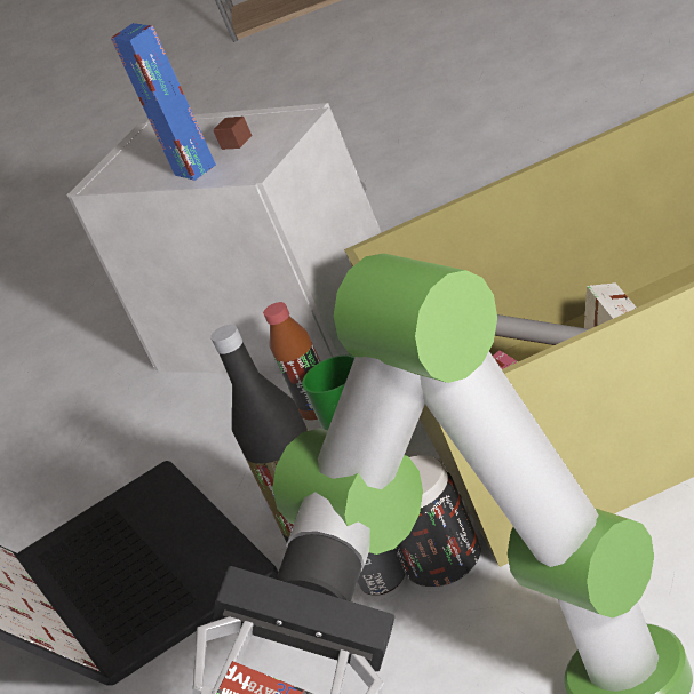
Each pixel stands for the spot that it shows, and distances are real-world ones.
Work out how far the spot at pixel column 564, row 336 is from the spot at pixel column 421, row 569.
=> Approximately 1.1 ft
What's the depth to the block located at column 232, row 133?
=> Approximately 7.9 ft
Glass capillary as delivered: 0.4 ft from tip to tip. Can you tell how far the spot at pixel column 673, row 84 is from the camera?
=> Approximately 9.2 ft
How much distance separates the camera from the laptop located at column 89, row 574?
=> Approximately 7.5 ft
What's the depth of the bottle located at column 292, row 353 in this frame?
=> Approximately 7.7 ft
